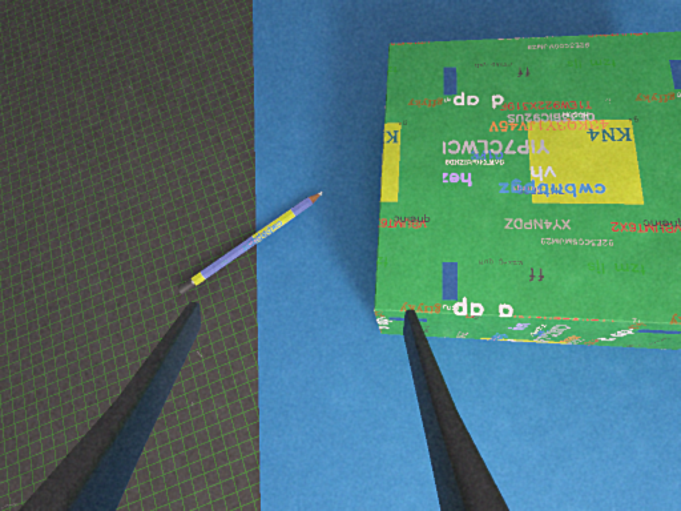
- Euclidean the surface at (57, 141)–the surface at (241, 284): 0.251 m
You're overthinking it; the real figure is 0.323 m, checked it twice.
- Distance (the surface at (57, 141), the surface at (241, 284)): 0.323 m
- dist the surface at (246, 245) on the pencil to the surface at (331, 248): 0.09 m
